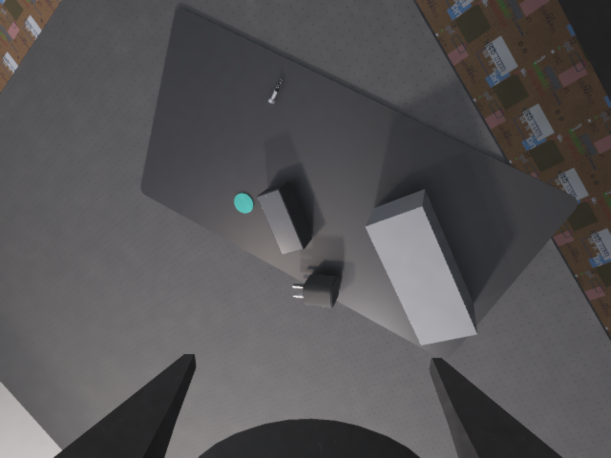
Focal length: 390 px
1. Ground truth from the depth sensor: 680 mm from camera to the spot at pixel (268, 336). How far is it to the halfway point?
340 mm.
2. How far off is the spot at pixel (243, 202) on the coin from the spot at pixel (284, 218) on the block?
89 mm.
